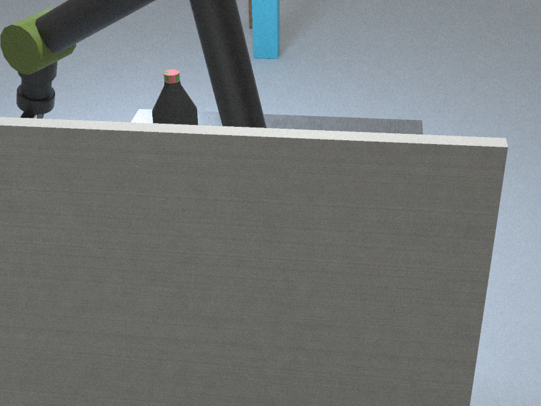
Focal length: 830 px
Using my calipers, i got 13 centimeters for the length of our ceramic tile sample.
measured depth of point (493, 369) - 230.4 centimeters
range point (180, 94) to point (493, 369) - 125.3 centimeters
